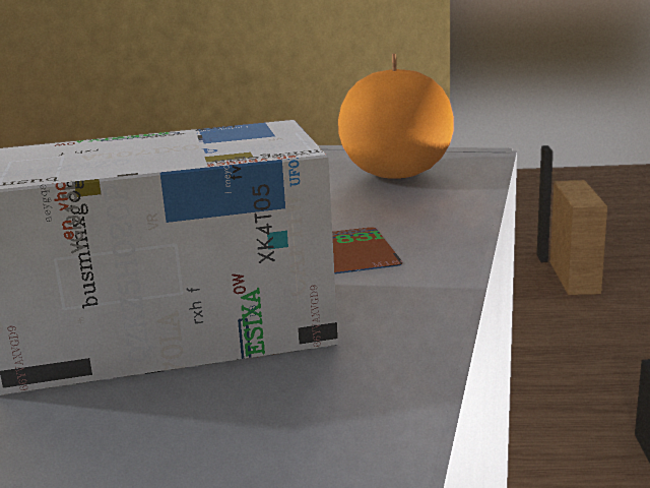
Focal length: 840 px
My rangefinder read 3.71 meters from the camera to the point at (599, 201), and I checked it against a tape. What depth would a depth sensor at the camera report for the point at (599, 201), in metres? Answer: 3.71
